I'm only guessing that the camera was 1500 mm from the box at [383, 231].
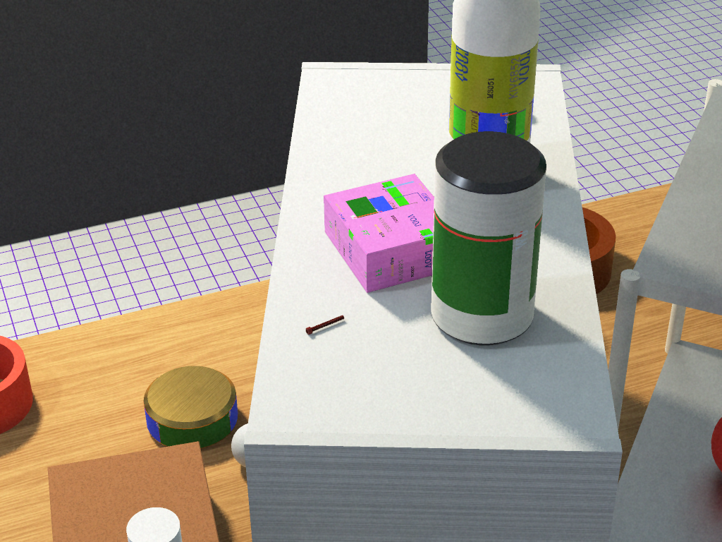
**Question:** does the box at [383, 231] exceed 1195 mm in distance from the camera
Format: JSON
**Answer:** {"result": false}

